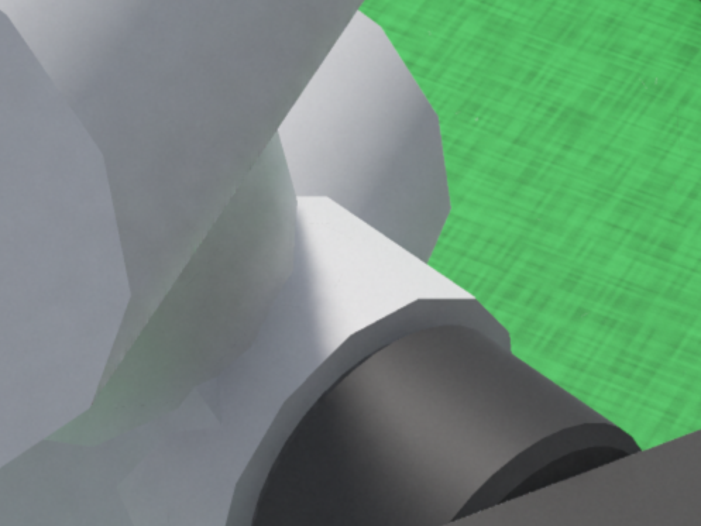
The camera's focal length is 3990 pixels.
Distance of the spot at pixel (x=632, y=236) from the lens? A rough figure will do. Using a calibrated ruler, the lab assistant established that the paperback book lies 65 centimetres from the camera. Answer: 124 centimetres
